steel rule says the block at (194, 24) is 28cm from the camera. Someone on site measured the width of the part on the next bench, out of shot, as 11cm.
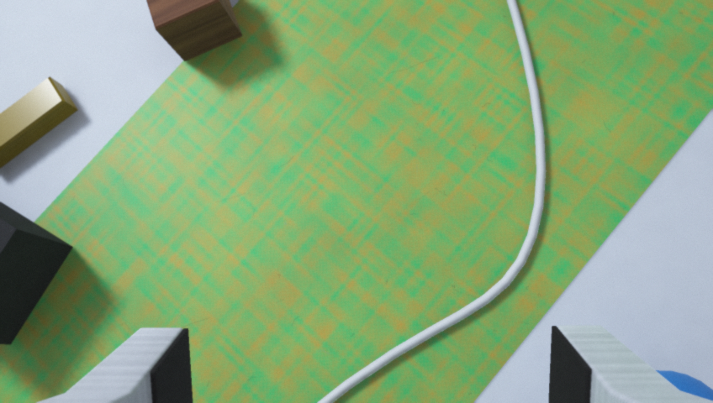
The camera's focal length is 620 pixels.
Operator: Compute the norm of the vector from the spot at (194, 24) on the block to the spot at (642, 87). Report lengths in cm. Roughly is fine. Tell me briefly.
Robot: I get 20cm.
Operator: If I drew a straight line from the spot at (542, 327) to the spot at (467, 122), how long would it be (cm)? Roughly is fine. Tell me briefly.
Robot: Straight line: 9cm.
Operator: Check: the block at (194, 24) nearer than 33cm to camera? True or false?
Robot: True.
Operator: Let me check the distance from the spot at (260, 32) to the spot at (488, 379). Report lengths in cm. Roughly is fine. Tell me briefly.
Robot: It comes to 19cm.
